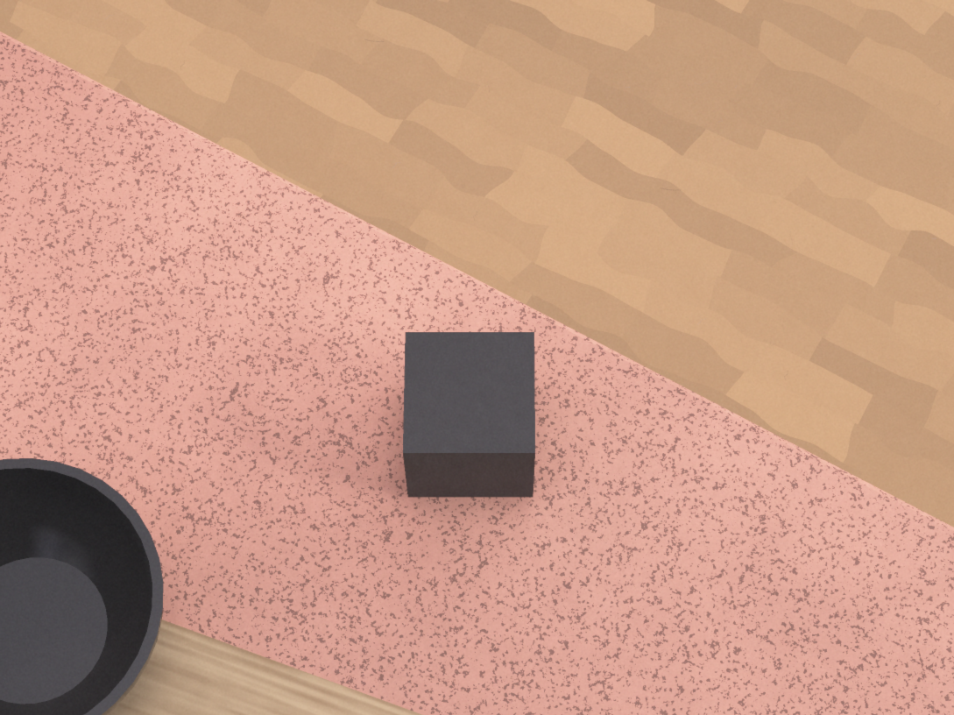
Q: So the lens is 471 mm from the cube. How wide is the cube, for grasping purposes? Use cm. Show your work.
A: Depth = 47.1 cm (your figure)
Opposite edges: (404, 414), (534, 414)
Span in pixels = 534 - 404 = 130 px
Focal length ≈ 2060 px
Physical span = depth · span in pixels / focal length = 47.1 · 130 / 2060 = 3.0 cm
